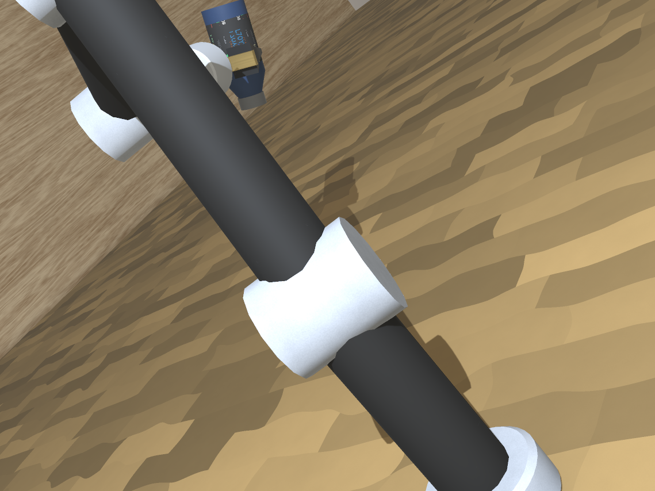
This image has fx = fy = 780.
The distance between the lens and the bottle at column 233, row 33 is 0.825 m.
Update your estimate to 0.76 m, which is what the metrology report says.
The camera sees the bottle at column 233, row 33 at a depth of 0.76 m.
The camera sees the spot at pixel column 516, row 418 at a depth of 0.53 m.
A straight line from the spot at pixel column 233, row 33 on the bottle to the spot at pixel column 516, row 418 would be 0.453 m long.
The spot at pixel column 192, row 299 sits 1.457 m from the camera.
